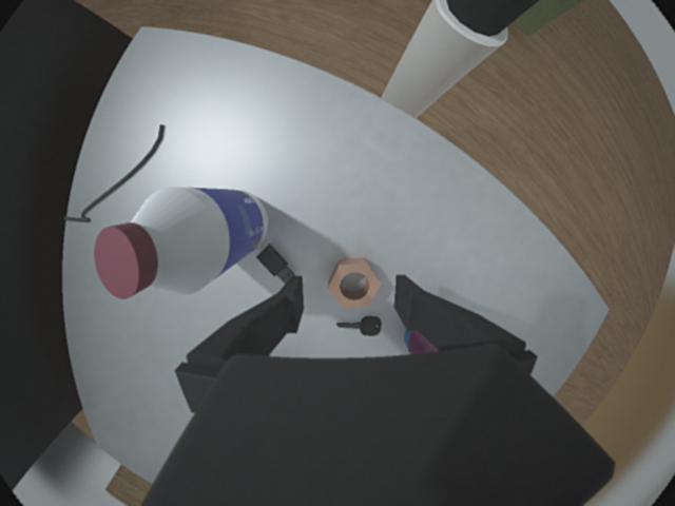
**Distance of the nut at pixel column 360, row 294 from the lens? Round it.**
0.22 metres

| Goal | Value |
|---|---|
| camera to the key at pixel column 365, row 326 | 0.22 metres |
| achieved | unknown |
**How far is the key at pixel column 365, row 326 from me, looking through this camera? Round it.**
0.23 metres

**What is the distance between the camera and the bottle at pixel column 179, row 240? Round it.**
0.1 metres

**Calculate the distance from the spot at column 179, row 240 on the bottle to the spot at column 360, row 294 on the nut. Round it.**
0.16 metres

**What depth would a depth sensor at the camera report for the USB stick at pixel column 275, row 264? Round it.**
0.21 metres

